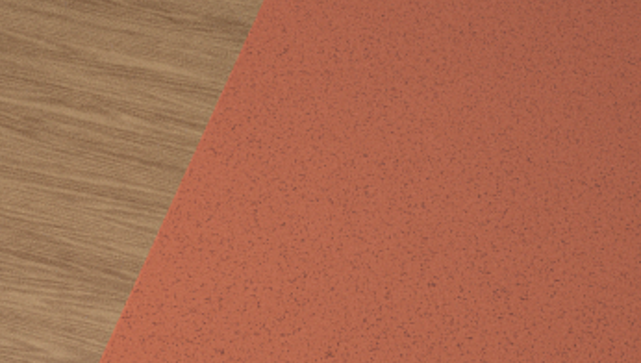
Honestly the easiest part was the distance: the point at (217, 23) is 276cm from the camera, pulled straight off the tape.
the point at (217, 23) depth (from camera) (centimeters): 276
